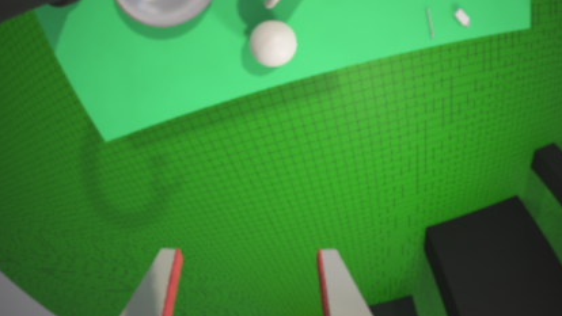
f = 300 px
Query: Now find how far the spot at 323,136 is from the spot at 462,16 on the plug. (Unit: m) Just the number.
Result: 1.053
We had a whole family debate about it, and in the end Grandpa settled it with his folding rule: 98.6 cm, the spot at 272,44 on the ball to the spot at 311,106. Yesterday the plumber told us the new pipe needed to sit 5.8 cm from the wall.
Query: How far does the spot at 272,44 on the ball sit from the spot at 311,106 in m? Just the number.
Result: 0.986
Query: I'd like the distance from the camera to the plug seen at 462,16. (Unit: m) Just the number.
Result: 0.334
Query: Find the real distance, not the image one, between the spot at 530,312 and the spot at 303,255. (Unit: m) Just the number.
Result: 1.501
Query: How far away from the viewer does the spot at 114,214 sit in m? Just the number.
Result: 1.707
